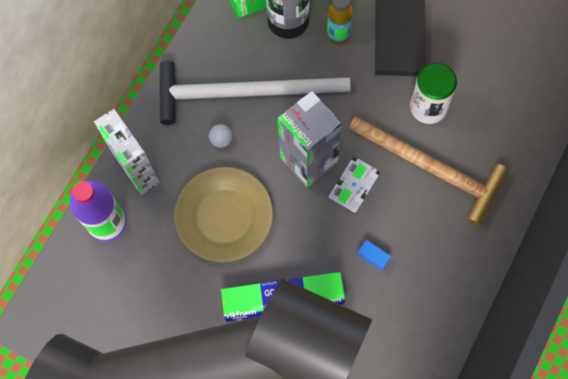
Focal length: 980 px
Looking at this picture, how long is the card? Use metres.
about 0.08 meters
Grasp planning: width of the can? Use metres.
about 0.06 meters
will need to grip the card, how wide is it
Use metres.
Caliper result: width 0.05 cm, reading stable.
It looks closer to 0.05 meters, so I'd double-check that 0.05 cm.
